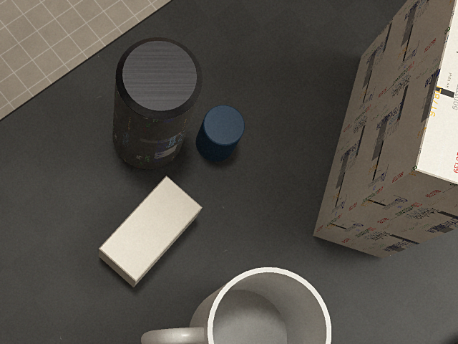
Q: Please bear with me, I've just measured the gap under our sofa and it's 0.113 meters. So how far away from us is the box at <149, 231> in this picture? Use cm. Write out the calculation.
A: Physical size ≈ 3.5 cm
Edges: (131, 214), (168, 248)
Apparent size = sqrt((168 - 131)^2 + (248 - 214)^2) = 50 px
Focal length ≈ 810 px
Depth = focal length * physical size / apparent size = 810 * 3.5 / 50 = 56.7 cm
